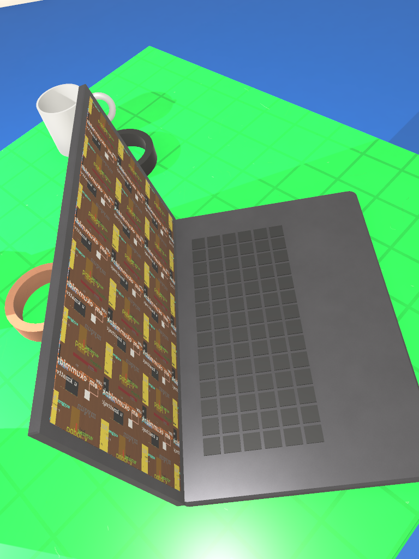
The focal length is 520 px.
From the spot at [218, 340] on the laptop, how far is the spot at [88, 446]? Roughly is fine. roughly 0.23 m
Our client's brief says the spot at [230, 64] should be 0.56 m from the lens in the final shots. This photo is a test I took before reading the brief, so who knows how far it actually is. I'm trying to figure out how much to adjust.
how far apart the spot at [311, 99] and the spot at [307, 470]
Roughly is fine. approx 1.61 m
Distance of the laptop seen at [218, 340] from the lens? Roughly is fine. 0.54 m.
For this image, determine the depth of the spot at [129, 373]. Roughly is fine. 0.42 m or so.
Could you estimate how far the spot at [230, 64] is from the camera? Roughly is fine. 2.03 m from the camera.
